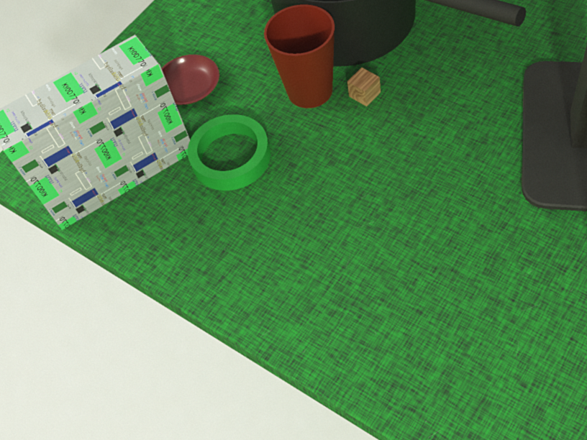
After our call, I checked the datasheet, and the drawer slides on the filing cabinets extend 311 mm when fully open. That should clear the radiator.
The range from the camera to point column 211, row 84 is 1043 mm.
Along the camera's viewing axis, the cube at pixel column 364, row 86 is 977 mm out.
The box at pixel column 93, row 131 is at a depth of 876 mm.
